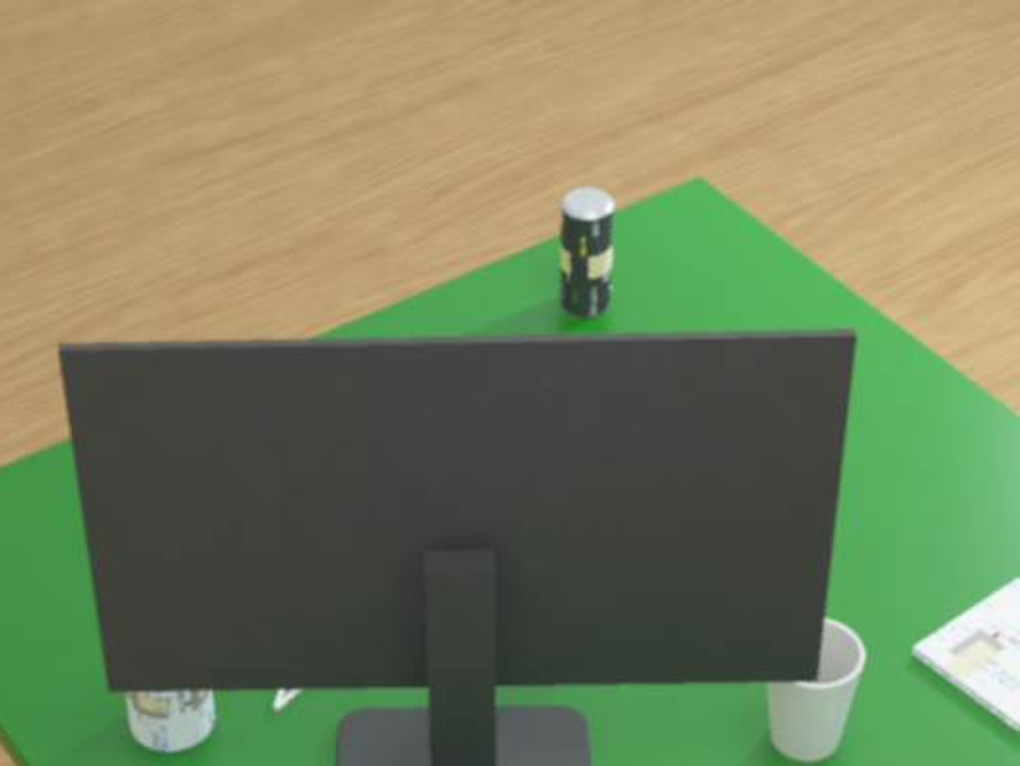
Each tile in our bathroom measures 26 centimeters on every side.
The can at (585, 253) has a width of 5 centimeters.
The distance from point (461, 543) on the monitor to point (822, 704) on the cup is 37 centimeters.
